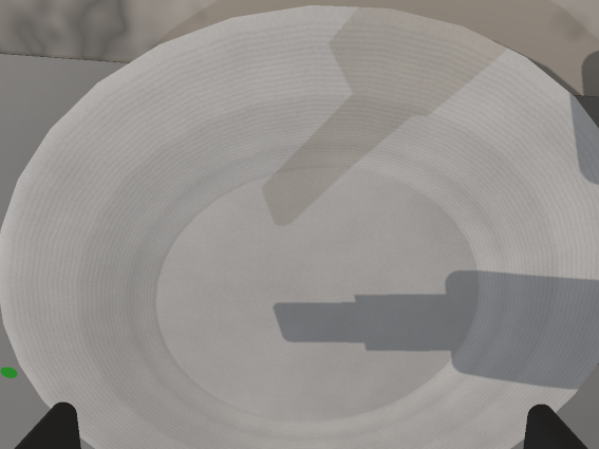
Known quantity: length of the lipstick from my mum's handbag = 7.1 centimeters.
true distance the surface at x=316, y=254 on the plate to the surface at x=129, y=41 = 8.3 centimeters
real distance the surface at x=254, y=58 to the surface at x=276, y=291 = 7.9 centimeters
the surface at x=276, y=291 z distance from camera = 15.5 centimeters
